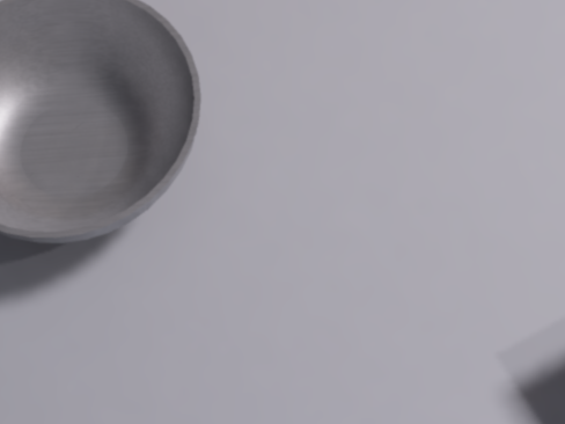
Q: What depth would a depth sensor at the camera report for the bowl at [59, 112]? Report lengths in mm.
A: 1152 mm
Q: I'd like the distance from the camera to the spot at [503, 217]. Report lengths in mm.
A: 1111 mm
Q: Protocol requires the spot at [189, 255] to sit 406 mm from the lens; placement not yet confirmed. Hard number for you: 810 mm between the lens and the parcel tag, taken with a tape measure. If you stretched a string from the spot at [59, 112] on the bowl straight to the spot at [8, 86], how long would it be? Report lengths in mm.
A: 27 mm
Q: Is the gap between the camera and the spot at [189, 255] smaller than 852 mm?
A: no
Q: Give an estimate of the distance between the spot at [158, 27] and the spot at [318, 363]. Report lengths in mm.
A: 171 mm
